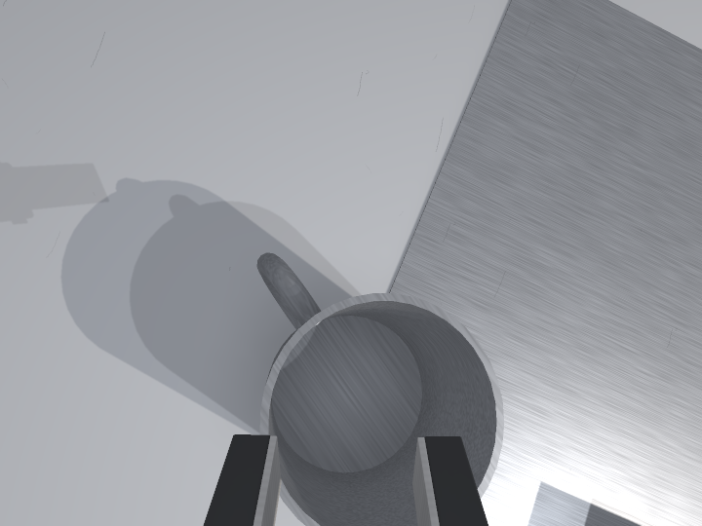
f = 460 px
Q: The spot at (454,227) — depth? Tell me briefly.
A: Roughly 11.4 inches.
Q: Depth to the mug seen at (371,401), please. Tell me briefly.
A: Close to 10.2 inches.
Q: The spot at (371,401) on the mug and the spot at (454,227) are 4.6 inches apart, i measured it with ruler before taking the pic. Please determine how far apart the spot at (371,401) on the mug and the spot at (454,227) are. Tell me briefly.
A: No need to estimate: it's 4.6 inches.
